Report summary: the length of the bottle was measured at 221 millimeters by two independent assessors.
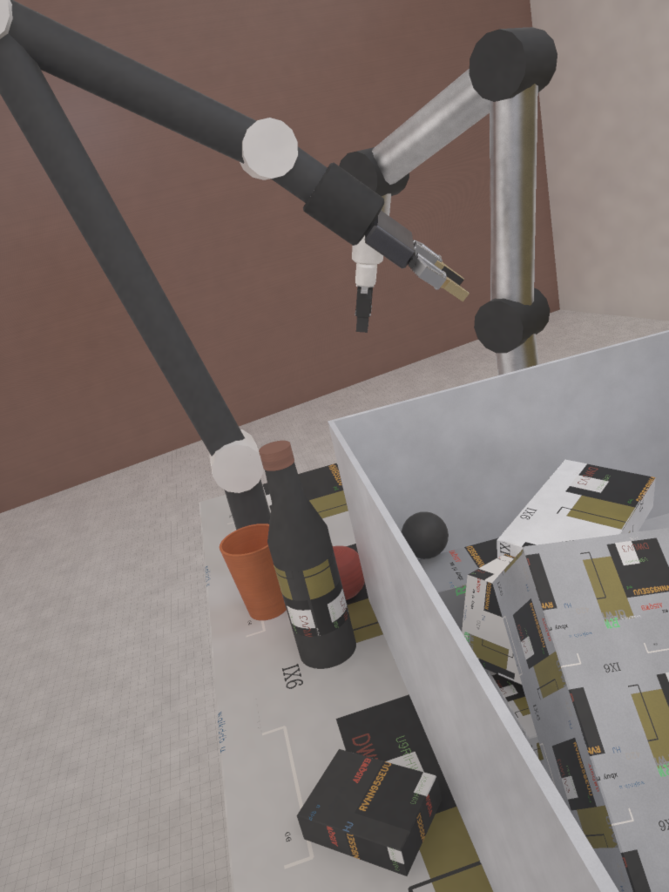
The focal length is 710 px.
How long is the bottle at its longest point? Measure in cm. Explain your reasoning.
Actual size = 22.1 cm (your figure)
There's nothing to calculate: the length is 22.1 cm.
